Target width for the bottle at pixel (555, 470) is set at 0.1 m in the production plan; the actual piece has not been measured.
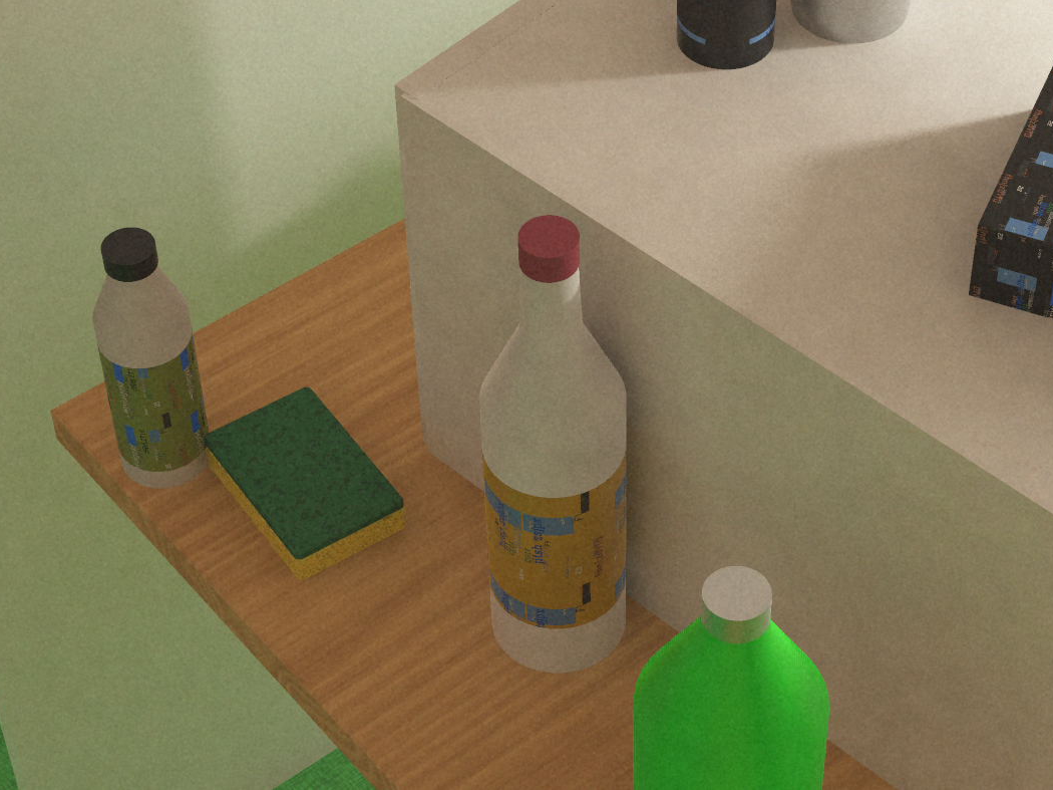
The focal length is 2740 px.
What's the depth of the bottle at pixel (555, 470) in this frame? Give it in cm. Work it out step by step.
Real size: about 7.4 cm
Edges: (482, 444), (624, 442)
Apparent size = sqrt((624 - 482)^2 + (444 - 442)^2) = 142 px
Depth = focal length * real size / apparent size = 2740 * 7.4 / 142 = 142.8 cm
